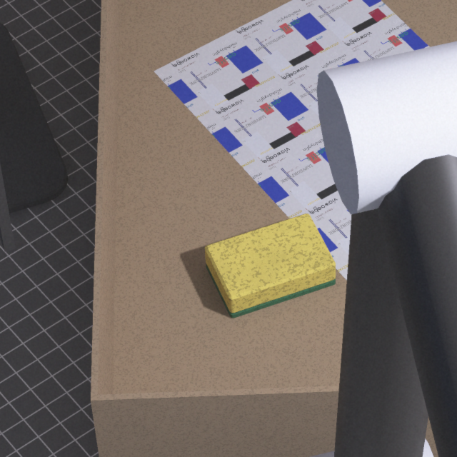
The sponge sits 1.72 meters from the camera.
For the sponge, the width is 0.06 meters.
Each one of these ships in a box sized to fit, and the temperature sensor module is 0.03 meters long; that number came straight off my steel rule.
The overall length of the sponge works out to 0.09 meters.
